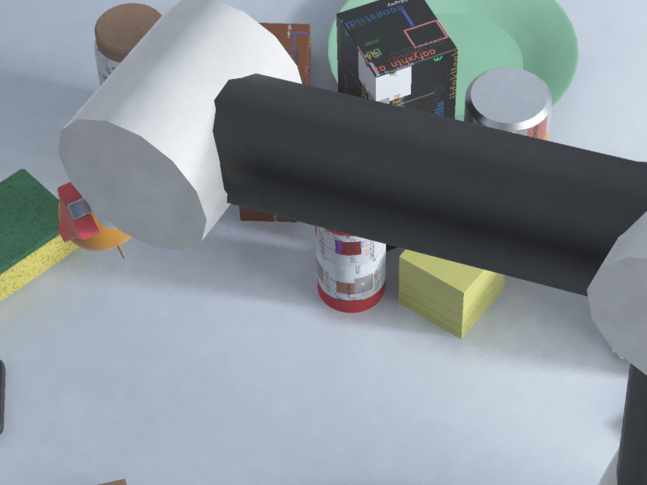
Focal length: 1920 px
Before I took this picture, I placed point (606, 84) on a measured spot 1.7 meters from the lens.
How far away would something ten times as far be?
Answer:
17 meters
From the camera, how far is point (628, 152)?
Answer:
about 1.65 meters
